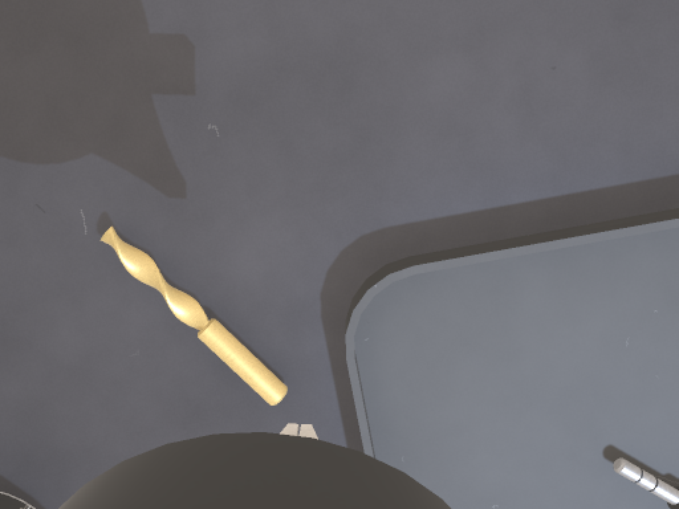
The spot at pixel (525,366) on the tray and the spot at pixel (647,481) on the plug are 6.8 centimeters apart.
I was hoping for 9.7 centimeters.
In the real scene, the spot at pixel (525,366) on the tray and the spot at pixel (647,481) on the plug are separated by 6.8 centimeters, point to point.
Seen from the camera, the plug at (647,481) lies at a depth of 23.9 centimeters.
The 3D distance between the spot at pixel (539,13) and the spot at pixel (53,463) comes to 26.6 centimeters.
